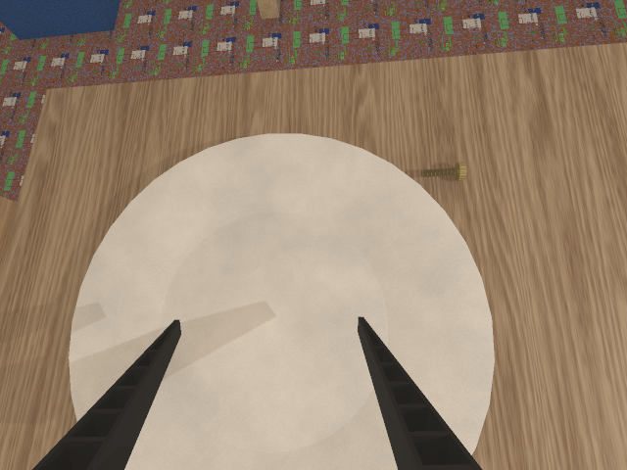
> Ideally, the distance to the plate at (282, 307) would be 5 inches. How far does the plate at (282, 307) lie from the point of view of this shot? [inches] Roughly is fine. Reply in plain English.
The scene depth at the plate at (282, 307) is 9 inches.
